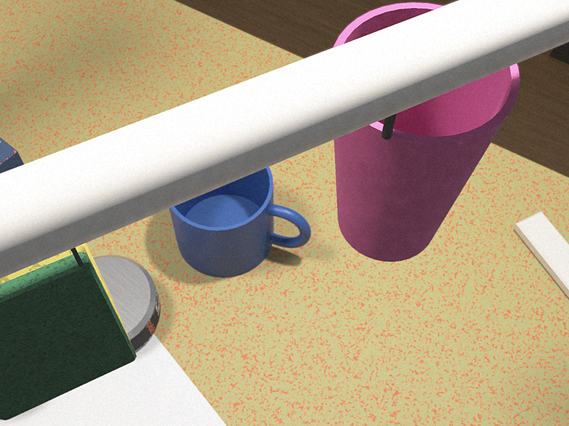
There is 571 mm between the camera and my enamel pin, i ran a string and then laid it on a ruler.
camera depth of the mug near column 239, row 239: 588 mm
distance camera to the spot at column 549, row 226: 657 mm
